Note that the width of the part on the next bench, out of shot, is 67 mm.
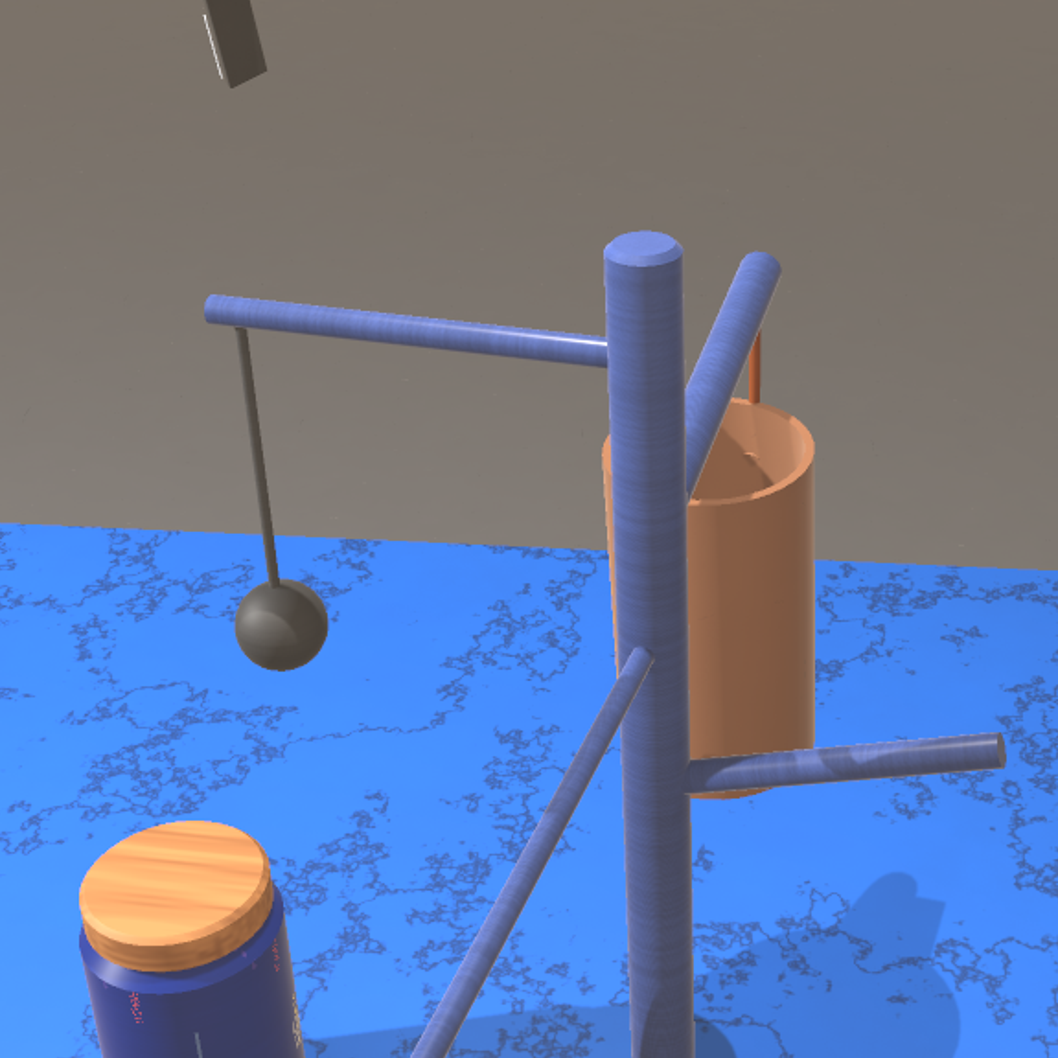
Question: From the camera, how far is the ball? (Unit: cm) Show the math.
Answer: True size ≈ 2.6 cm
Opposite edges: (249, 657), (314, 592)
Size in the image = √((314 - 249)² + (657 - 592)²) = 92 px
Focal length ≈ 1990 px
Distance from the camera = focal length · true size / size in the image = 1990 · 2.6 / 92 = 56.2 cm
